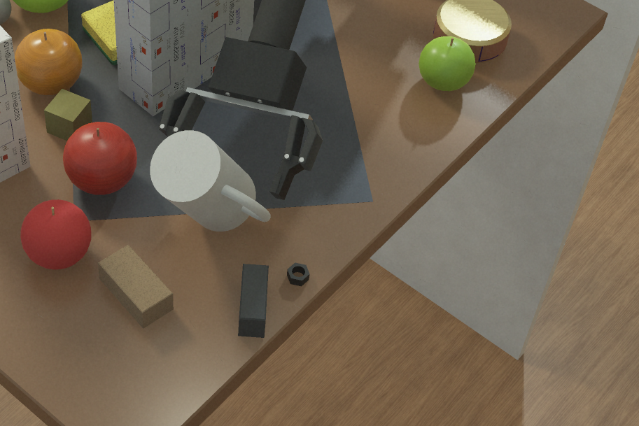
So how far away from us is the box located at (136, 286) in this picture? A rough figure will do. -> Maybe 47 inches.
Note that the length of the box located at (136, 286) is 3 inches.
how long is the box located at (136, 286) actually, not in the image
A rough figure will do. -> The answer is 3 inches.
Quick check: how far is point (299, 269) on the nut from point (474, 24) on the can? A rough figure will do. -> 15 inches
